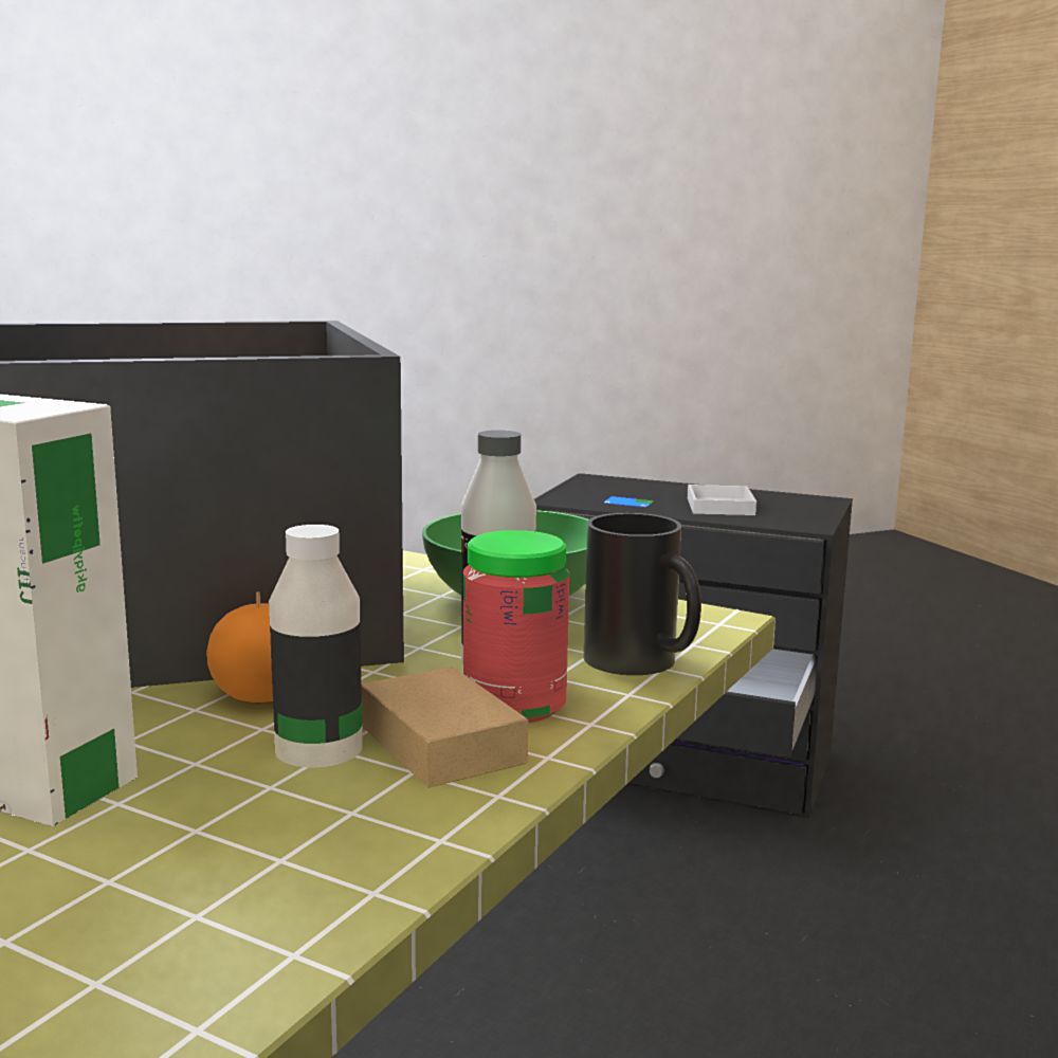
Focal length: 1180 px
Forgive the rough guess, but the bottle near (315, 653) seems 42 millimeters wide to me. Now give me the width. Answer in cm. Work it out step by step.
Distance ≈ 68.2 cm
Opposite edges: (271, 647), (360, 644)
Size in pixels = √((360 − 271)² + (647 − 644)²) = 89 px
Physical size = distance × size in pixels / focal length = 68.2 × 89 / 1180 = 5.1 cm
